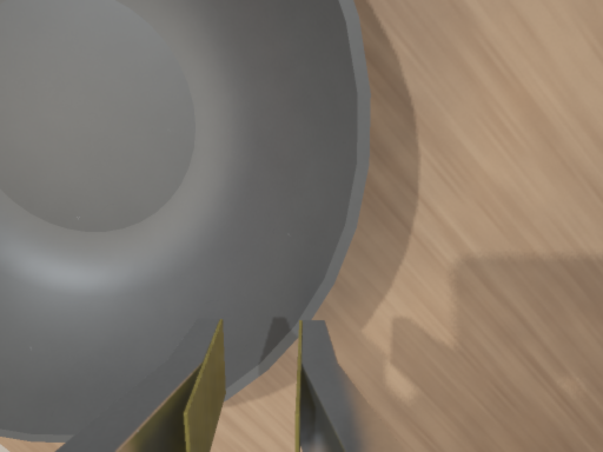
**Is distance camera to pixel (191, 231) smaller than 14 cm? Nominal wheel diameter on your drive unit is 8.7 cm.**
no

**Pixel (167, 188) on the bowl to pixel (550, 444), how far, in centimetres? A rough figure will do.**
18 cm

